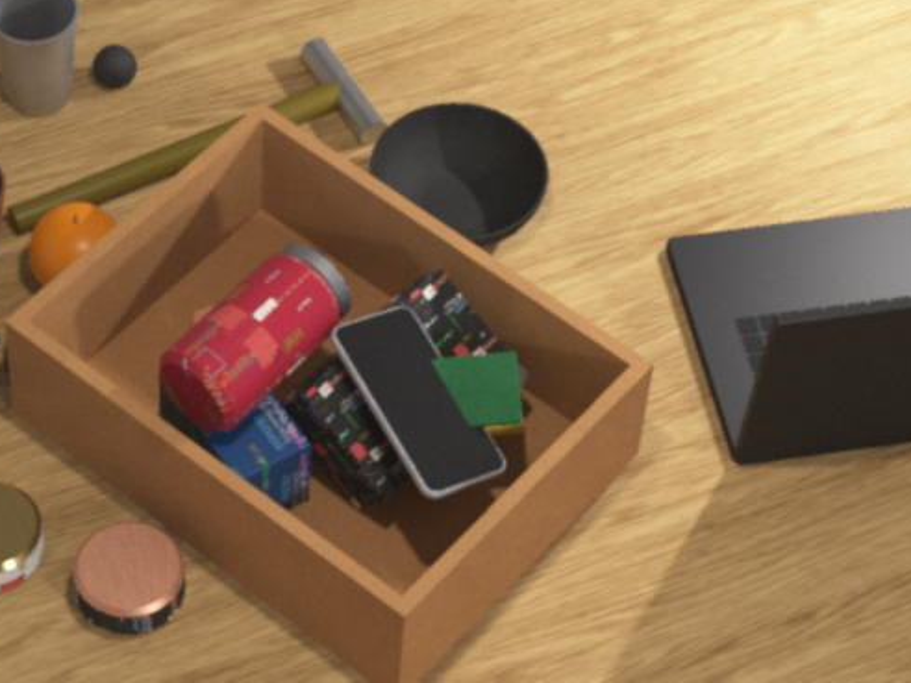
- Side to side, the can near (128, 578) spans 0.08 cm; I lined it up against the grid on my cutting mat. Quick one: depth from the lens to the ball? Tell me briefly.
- Somewhere near 2.67 m.
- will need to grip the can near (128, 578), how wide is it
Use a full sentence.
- I think there's been a mix-up: it looks like 0.08 m, not 0.08 cm.
